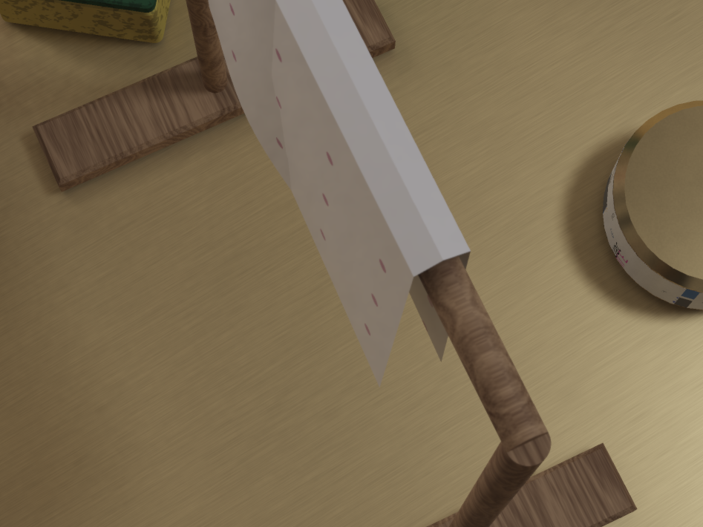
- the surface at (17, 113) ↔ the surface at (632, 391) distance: 12 inches
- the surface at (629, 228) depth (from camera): 25 inches
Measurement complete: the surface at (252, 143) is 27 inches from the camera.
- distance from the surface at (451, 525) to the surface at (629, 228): 7 inches
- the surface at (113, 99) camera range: 27 inches
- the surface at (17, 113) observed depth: 27 inches
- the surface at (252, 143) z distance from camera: 27 inches
